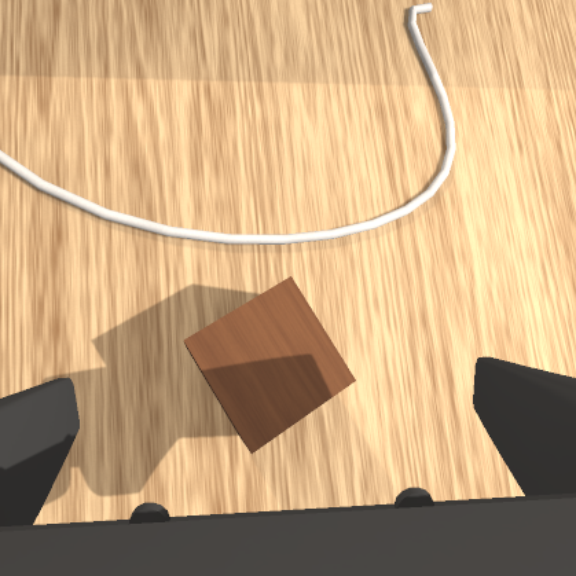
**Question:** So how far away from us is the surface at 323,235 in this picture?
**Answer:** 0.191 m

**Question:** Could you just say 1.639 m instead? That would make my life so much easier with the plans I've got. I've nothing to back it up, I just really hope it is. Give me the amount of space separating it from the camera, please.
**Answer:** 0.191 m

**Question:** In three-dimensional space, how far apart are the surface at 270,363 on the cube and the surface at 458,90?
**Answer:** 0.172 m

